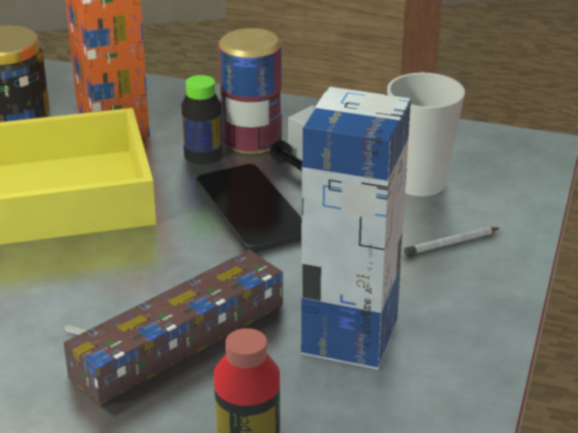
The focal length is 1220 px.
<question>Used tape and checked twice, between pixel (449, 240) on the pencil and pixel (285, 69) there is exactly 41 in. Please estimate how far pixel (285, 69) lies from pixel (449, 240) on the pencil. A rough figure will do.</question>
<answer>41 in</answer>
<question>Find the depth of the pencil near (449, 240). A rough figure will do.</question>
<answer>35 in</answer>
